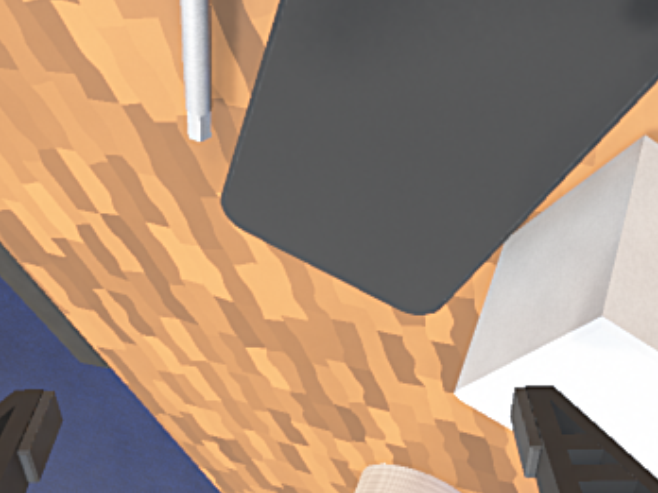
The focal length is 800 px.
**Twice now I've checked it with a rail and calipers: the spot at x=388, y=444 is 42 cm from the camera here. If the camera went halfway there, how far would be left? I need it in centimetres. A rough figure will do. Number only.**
21

